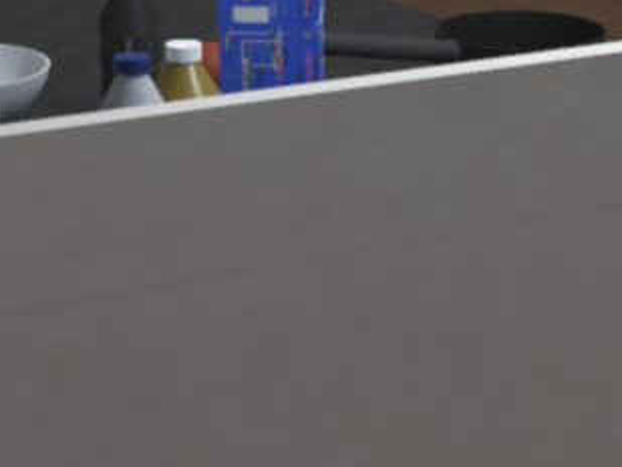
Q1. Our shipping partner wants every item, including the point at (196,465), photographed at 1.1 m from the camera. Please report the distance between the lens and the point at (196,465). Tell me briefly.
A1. Maybe 1.25 m.

